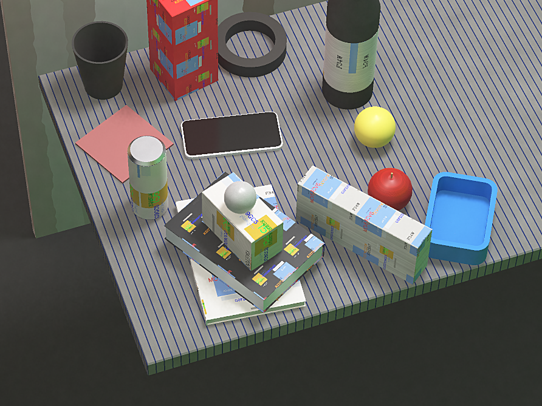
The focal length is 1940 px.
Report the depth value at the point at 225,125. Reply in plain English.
The point at 225,125 sits about 284 cm away.
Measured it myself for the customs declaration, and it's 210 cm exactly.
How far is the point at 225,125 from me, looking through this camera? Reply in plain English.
That's given as 210 cm.
